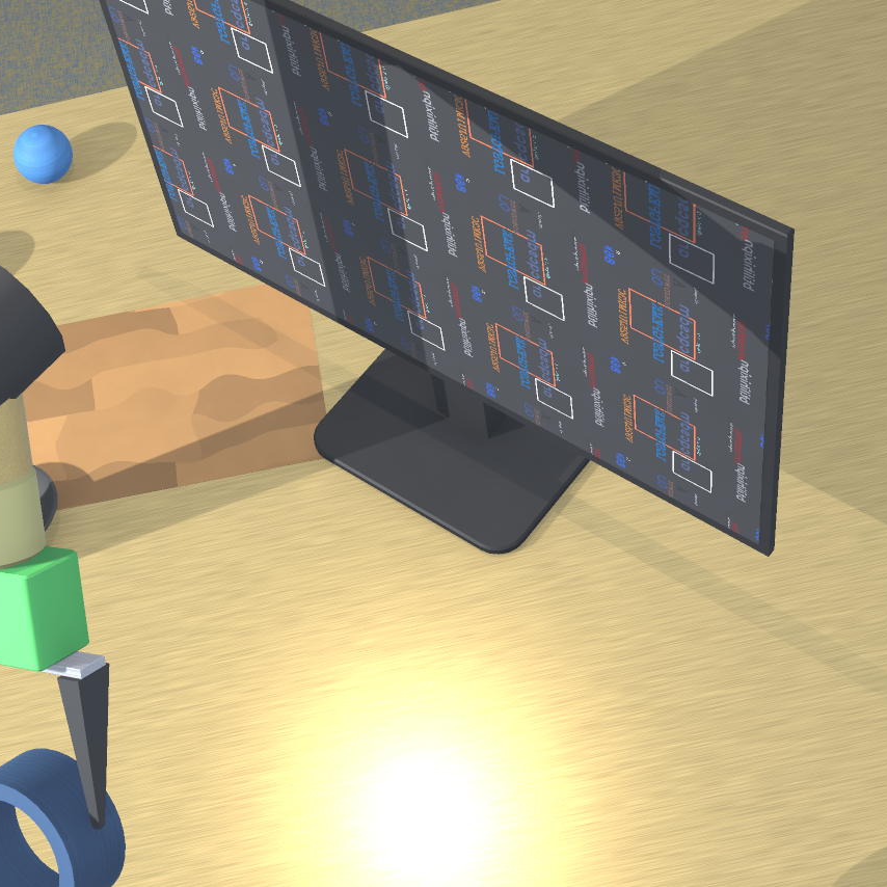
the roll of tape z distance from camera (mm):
1145
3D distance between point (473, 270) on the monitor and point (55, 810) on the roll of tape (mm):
552
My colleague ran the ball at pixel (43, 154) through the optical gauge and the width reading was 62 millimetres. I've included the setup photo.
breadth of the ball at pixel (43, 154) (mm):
62
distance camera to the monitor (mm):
1626
